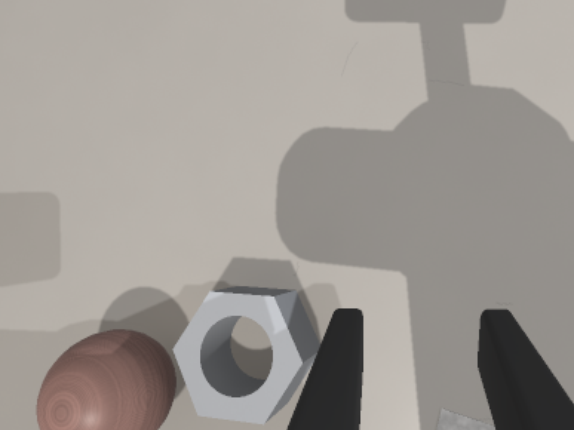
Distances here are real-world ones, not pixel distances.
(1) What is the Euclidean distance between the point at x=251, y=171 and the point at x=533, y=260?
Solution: Around 10.6 cm
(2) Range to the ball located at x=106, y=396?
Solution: Around 16.1 cm
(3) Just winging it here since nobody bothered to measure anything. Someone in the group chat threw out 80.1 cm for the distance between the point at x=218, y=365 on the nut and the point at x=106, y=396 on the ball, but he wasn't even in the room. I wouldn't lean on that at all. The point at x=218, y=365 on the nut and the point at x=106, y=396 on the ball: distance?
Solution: Around 3.4 cm
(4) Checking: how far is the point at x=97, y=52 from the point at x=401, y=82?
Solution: Around 13 cm
